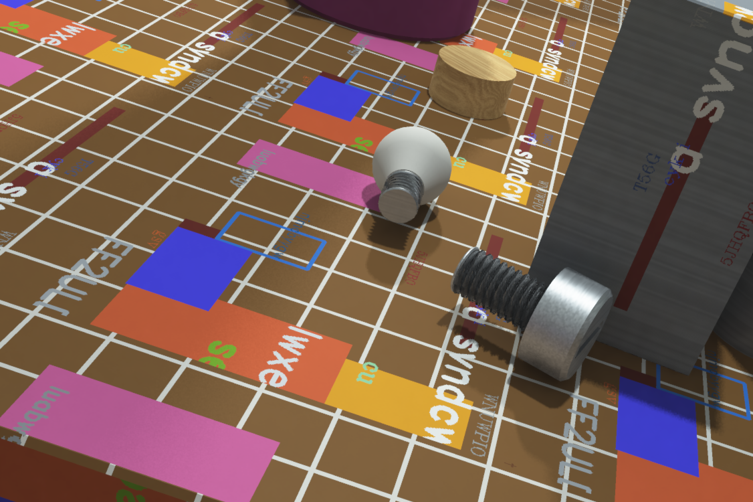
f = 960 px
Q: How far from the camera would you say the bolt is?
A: 33.3 centimetres
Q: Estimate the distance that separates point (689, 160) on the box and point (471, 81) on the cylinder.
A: 20.6 centimetres
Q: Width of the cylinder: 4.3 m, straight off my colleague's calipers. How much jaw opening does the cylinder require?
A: It looks closer to 4.3 centimetres, so I'd double-check that 4.3 m.
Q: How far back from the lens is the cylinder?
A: 51.7 centimetres
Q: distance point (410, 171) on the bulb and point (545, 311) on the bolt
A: 10.1 centimetres
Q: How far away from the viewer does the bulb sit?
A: 40.1 centimetres
